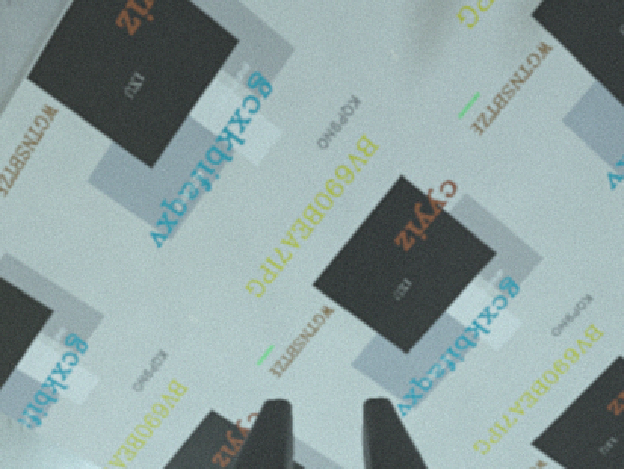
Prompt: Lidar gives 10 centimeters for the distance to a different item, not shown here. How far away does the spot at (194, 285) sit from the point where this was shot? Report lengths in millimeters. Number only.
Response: 147

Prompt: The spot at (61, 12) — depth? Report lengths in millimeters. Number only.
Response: 133

